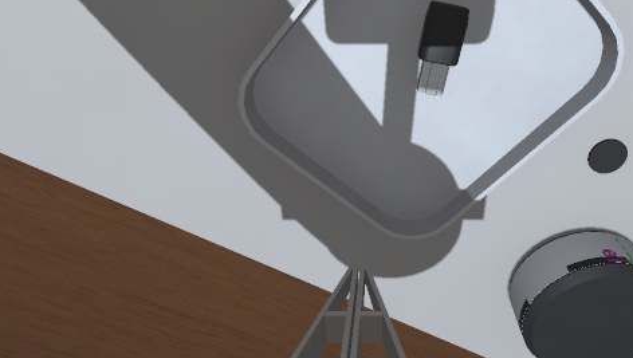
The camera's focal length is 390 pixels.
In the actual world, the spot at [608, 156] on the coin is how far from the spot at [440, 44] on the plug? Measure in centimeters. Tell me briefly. 11.3 centimetres
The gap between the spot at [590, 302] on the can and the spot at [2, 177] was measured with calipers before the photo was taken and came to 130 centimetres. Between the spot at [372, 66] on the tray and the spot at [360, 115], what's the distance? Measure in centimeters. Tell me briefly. It comes to 2.6 centimetres.
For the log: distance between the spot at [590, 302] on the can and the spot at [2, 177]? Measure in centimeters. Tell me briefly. 130 centimetres
